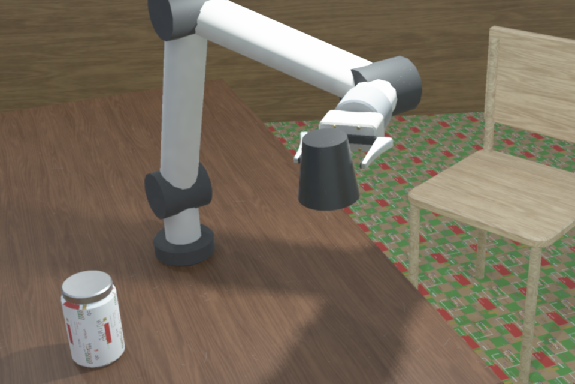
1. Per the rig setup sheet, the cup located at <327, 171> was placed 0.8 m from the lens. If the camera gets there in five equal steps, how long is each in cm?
16
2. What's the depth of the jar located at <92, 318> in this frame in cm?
96.1
